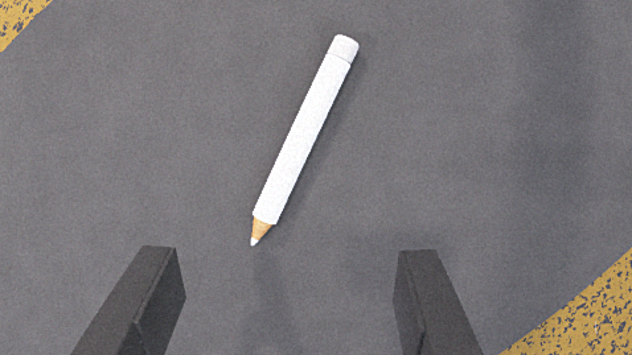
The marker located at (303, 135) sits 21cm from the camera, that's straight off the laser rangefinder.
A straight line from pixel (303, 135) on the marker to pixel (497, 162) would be 11cm long.
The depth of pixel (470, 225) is 23cm.
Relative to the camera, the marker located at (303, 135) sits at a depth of 21cm.
